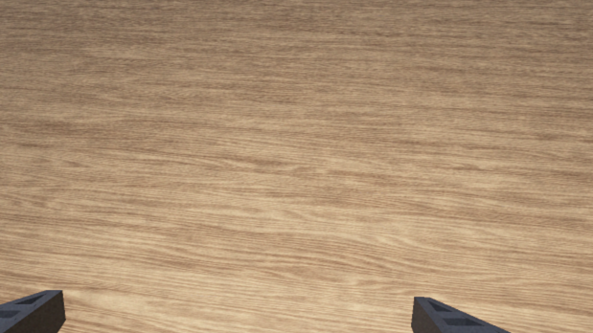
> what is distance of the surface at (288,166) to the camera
Roughly 1.369 meters from the viewpoint.
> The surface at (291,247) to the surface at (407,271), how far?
Around 0.306 meters.
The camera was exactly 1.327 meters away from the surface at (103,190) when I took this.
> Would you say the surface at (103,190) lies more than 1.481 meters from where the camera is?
nope
